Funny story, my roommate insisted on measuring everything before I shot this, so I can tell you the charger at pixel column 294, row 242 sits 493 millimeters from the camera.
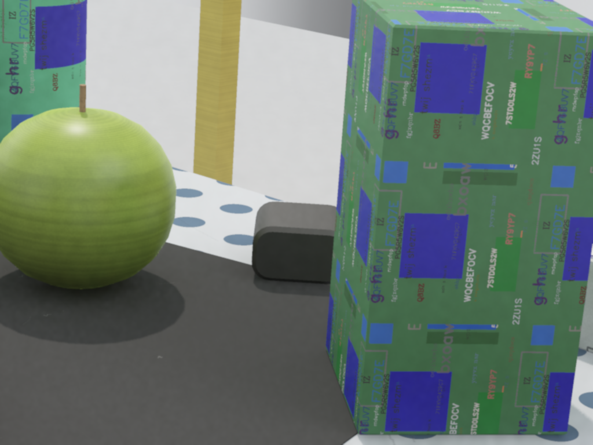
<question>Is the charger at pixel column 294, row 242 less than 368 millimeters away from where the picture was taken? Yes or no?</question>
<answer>no</answer>
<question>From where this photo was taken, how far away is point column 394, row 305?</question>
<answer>374 millimeters</answer>
